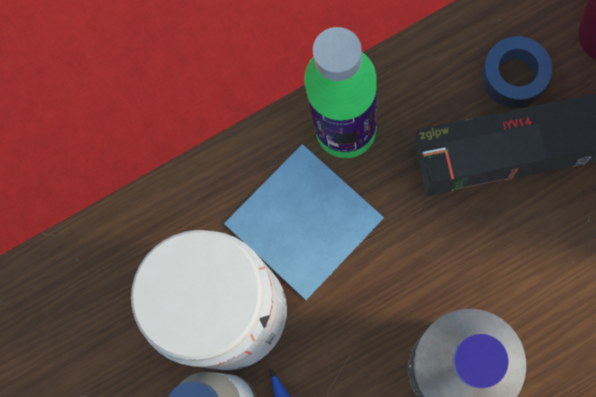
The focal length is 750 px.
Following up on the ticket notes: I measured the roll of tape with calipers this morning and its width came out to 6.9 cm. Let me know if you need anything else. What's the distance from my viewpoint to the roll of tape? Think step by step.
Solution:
Actual size: about 6.9 cm (given)
Endpoints: (486, 57), (546, 87)
Size in pixels = sqrt((546 - 486)^2 + (87 - 57)^2) = 67 px
Distance = focal length * actual size / size in pixels = 750 * 6.9 / 67 = 77.2 cm
